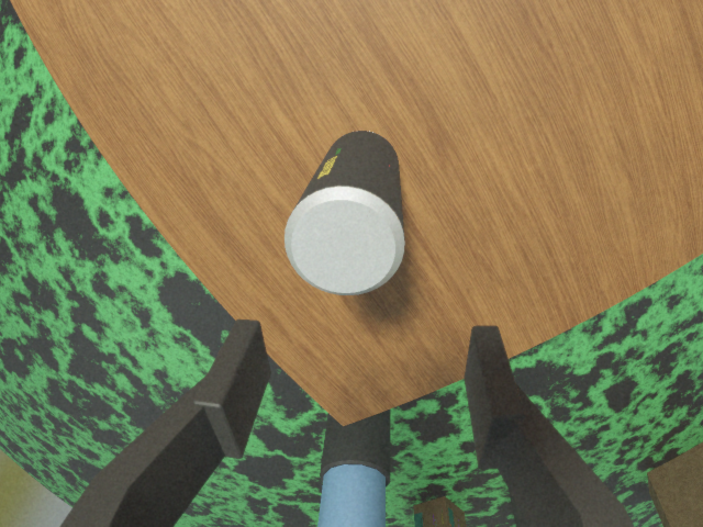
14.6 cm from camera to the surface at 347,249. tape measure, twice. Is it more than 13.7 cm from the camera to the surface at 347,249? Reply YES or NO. YES
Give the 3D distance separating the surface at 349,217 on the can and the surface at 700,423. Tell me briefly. Straight line: 232.8 cm.
